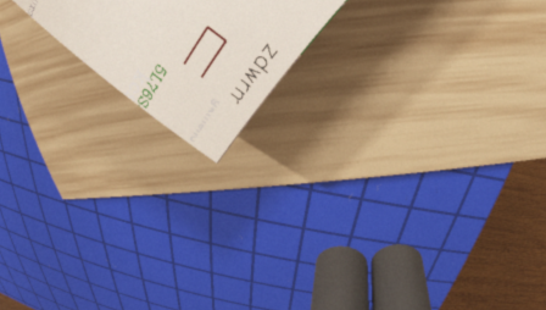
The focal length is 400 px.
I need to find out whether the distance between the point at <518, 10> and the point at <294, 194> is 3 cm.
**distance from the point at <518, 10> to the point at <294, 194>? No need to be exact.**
~18 cm.

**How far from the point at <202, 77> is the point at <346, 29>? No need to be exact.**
~8 cm.

